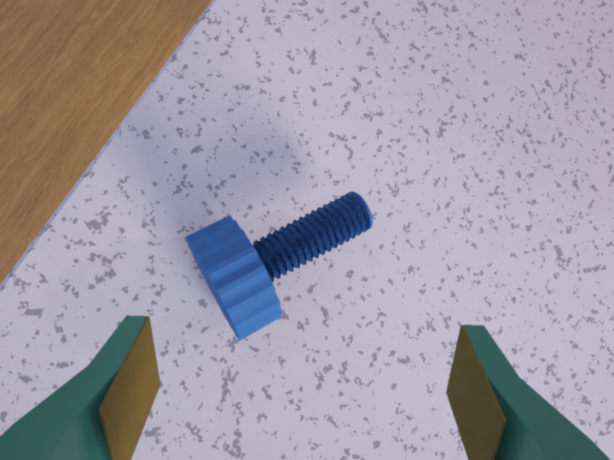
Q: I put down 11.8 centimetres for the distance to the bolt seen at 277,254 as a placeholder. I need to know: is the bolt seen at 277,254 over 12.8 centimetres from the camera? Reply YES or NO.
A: YES
